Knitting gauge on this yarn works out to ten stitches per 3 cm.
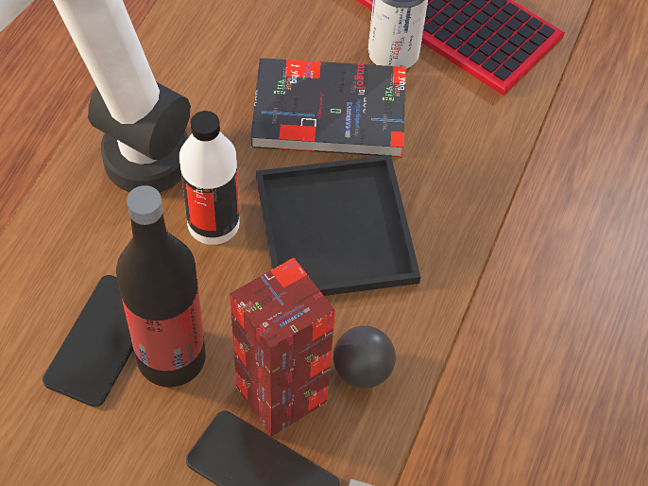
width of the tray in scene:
16 cm.
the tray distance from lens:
135 cm.
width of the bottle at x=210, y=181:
6 cm.
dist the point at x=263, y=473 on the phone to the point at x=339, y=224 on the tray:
32 cm.
